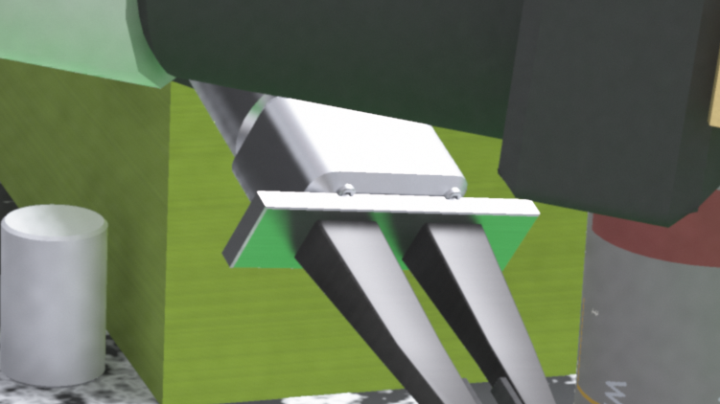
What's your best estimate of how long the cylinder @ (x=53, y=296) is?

Roughly 6.4 centimetres

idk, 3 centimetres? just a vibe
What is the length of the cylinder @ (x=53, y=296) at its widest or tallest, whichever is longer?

Roughly 6.4 centimetres

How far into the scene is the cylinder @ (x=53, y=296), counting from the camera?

Roughly 111.9 centimetres

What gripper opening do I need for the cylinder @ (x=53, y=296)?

Roughly 3.6 centimetres

